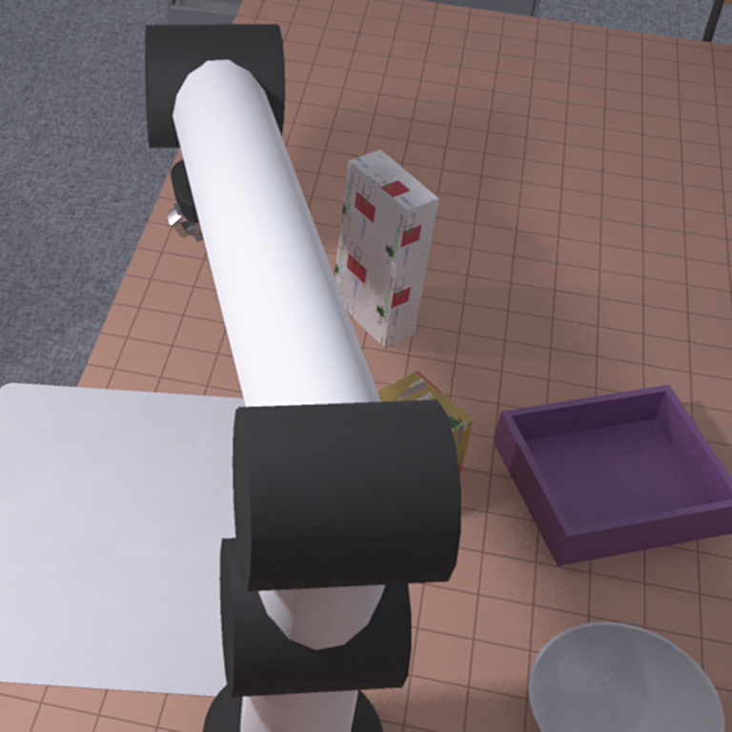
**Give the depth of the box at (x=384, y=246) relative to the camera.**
1.31 m.

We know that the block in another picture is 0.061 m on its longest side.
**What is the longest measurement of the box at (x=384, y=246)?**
0.19 m.

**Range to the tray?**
1.27 m.

